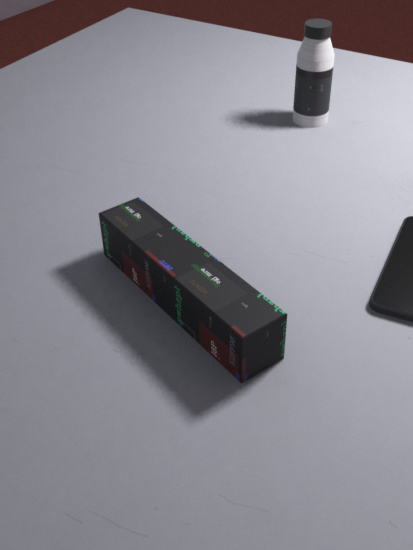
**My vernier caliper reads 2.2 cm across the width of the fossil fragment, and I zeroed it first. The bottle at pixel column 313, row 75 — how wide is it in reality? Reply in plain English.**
roughly 4.2 cm

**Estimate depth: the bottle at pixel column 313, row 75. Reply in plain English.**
It's 77.8 cm away.

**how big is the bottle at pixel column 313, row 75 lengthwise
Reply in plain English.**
Roughly 12.2 cm.

